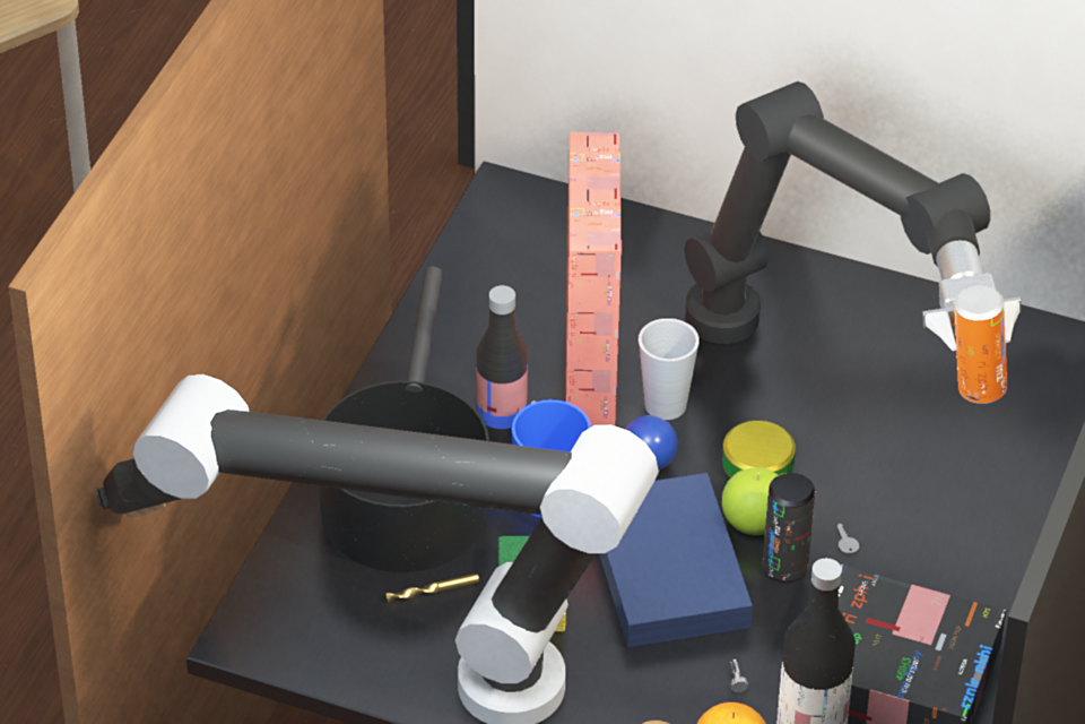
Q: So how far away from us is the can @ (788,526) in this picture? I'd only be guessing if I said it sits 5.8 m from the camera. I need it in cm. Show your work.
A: True span ≈ 5.1 cm
Edges: (765, 525), (810, 528)
Apparent span = √((810 − 765)² + (528 − 525)²) = 45 px
Focal length ≈ 3660 px
Depth = focal length × true span / apparent span = 3660 × 5.1 / 45 = 414.8 cm
